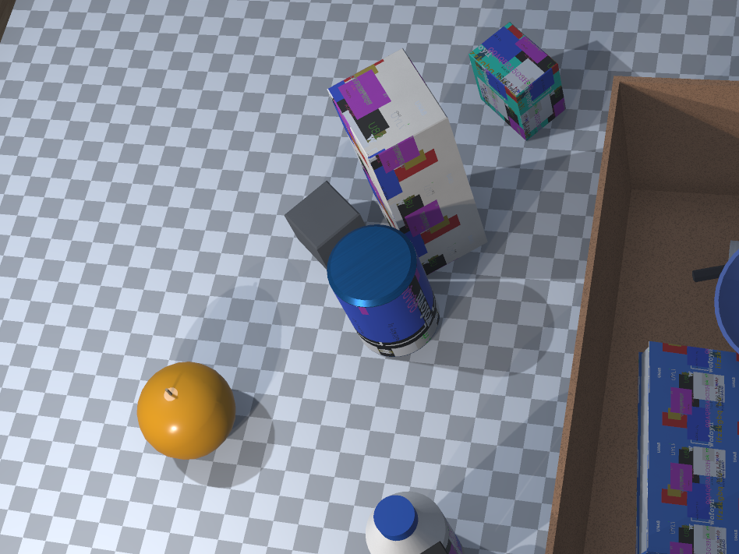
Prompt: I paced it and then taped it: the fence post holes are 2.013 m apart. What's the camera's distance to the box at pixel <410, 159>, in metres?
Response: about 1.049 m

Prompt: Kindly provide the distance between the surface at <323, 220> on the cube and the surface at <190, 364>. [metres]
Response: about 0.17 m

